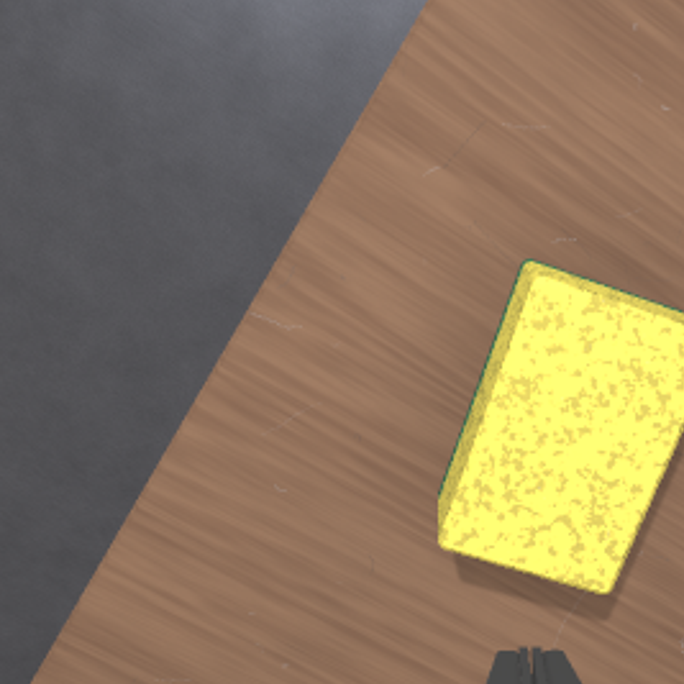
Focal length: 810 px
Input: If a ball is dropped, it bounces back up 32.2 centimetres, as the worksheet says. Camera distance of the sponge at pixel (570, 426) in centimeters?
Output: 23.6
